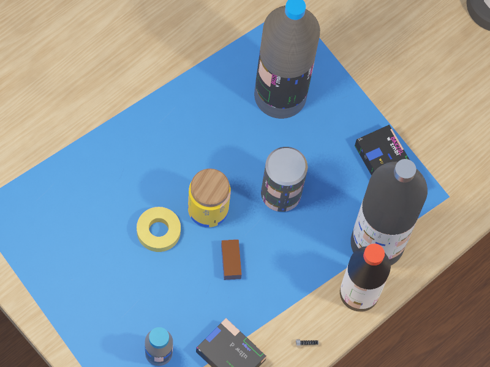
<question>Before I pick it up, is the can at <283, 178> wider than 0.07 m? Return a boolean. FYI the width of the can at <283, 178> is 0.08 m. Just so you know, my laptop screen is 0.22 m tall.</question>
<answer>True.</answer>
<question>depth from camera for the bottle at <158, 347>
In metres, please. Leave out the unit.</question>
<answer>3.04</answer>
